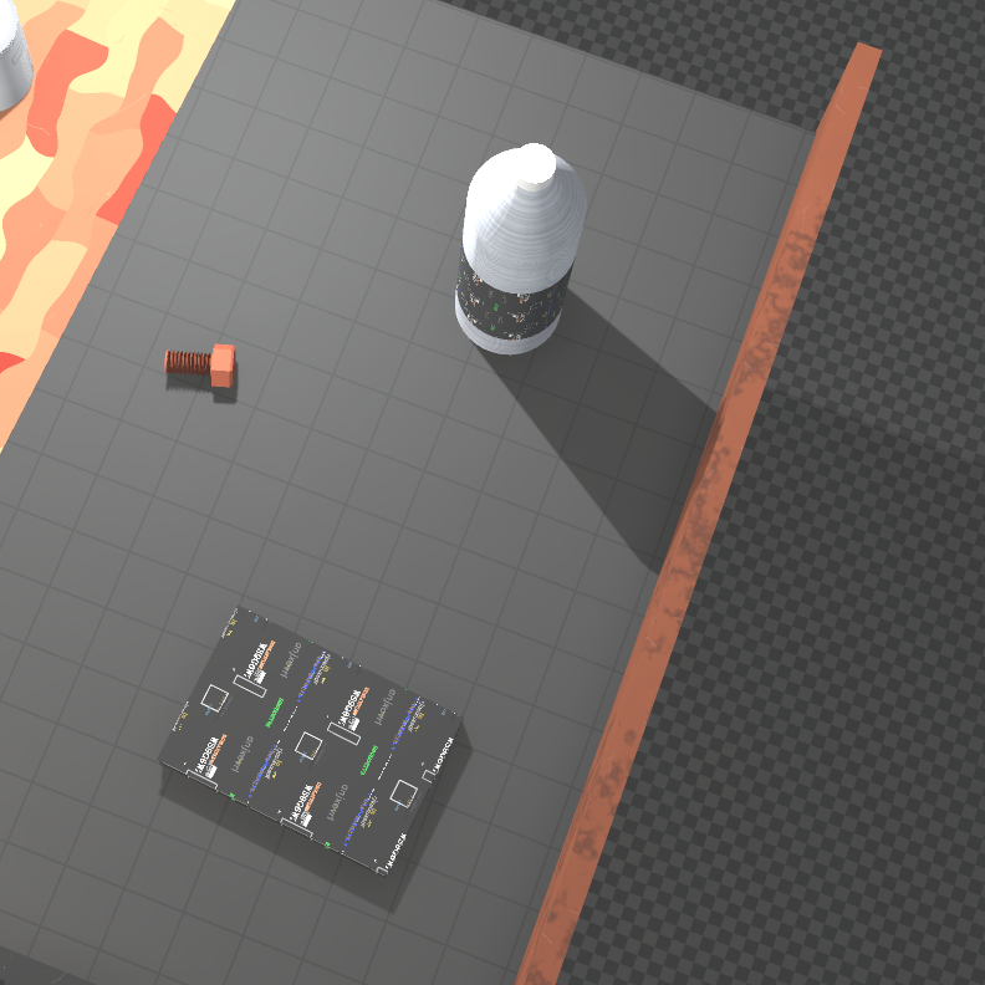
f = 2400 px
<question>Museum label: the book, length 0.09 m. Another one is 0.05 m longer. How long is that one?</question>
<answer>0.14 m</answer>
